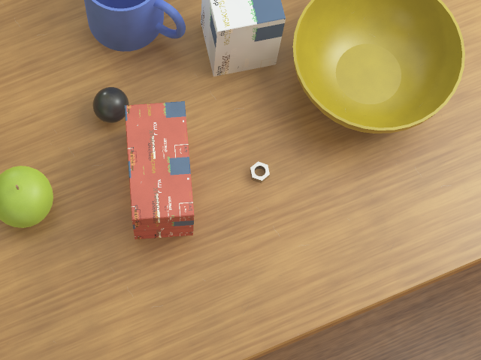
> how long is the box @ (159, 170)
142 mm
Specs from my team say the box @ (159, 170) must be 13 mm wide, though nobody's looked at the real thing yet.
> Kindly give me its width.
63 mm
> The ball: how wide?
35 mm
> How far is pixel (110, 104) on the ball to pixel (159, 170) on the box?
113 mm
